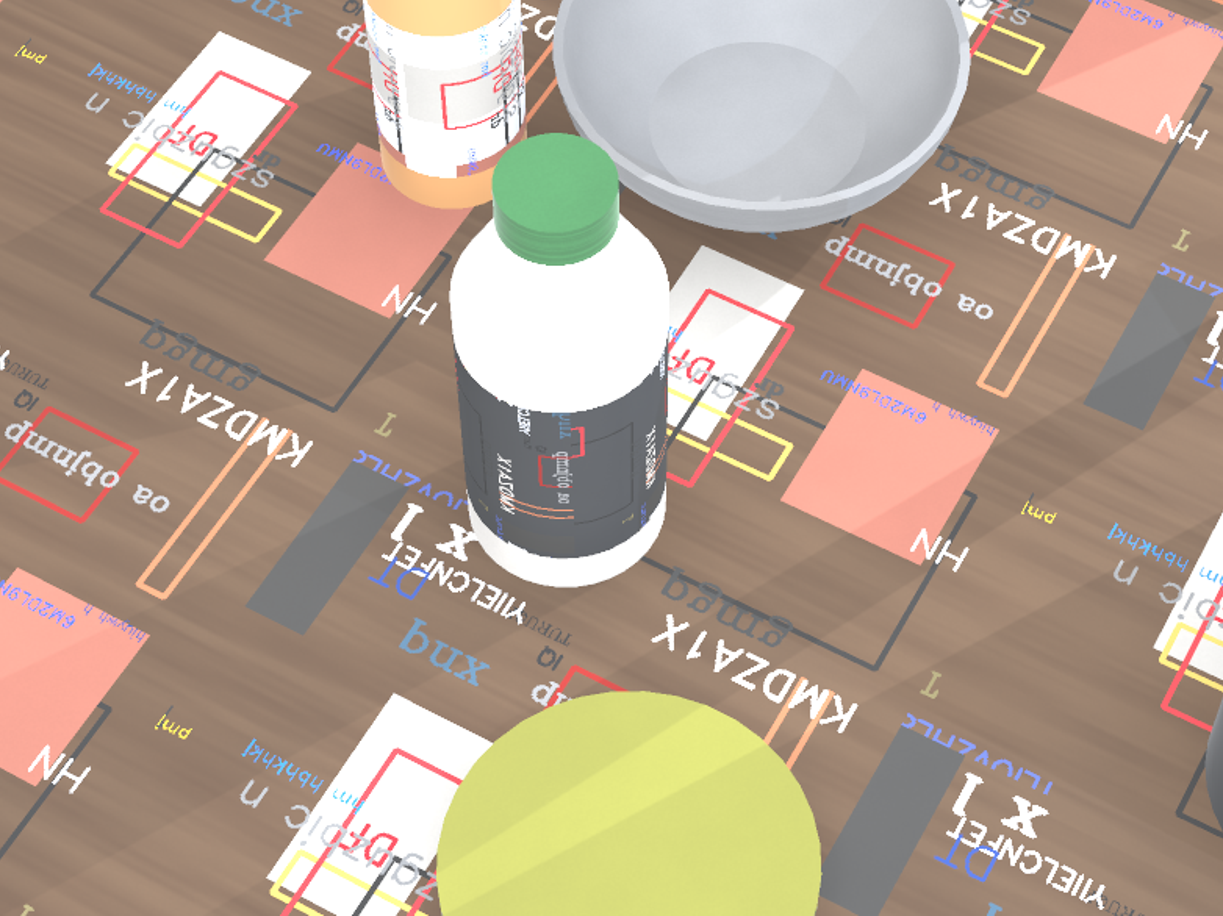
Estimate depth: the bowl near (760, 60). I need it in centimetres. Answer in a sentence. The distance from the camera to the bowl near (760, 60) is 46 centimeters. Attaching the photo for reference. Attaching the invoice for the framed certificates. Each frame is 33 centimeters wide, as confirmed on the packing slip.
It's 46 centimeters, as stated.
